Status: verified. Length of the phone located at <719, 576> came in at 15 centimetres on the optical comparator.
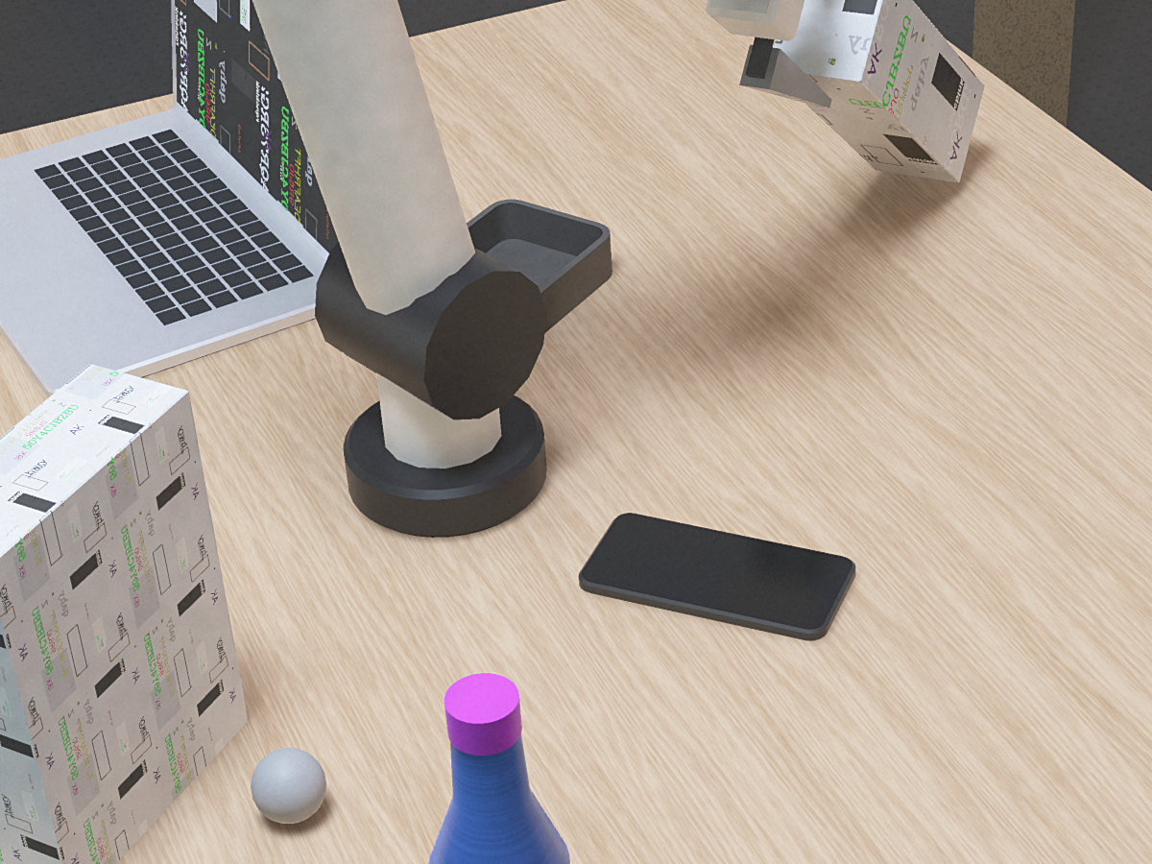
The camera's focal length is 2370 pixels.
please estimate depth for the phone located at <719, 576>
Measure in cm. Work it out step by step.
True size = 15.0 cm, as given
Edges: (593, 550), (842, 601)
Size in pixels = √((842 - 593)² + (601 - 550)²) = 254 px
Depth = focal length · true size / size in pixels = 2370 · 15.0 / 254 = 140.0 cm
